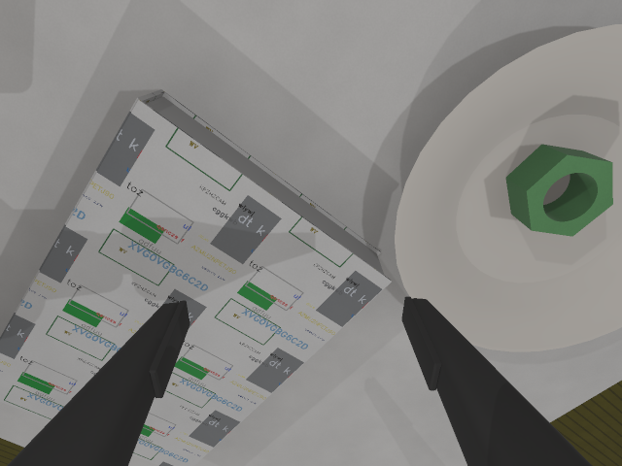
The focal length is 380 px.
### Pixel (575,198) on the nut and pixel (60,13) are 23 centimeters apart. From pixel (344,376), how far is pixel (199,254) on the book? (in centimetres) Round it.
I get 13 centimeters.

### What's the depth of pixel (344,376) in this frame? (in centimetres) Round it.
24 centimeters from the camera.

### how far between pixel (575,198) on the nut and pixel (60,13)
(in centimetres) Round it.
Straight line: 23 centimeters.

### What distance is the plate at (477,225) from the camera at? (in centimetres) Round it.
Depth: 19 centimeters.

